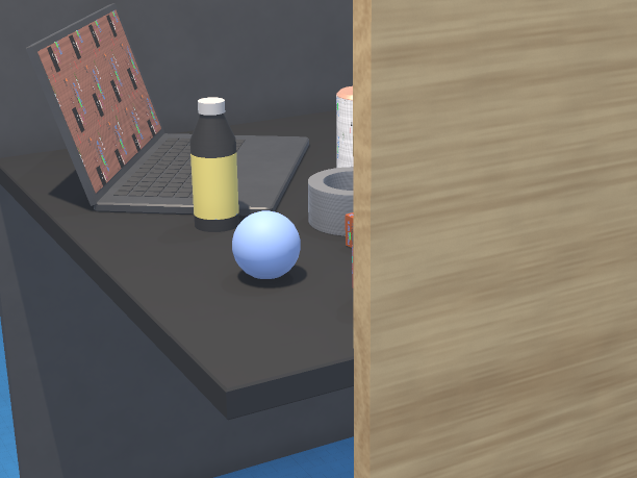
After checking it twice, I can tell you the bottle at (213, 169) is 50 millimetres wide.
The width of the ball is 68 millimetres.
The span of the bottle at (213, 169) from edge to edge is 50 millimetres.
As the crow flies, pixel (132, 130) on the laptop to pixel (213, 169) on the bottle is 309 millimetres.
